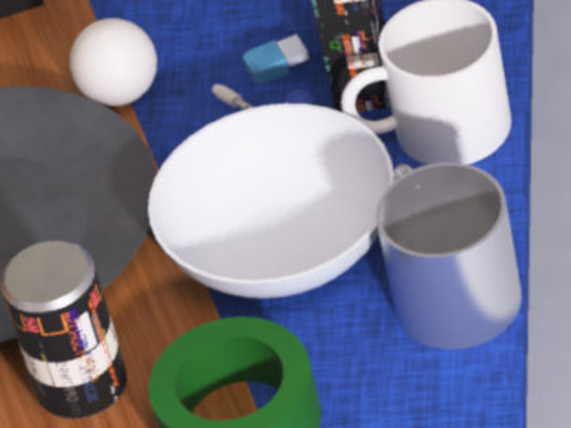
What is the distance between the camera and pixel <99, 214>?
2.48 meters.

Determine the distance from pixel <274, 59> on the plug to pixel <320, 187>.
0.14 meters.

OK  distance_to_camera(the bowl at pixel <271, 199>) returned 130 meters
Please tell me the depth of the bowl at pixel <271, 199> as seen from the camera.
That 130 meters doesn't fit this picture. I'd estimate 2.47 meters.

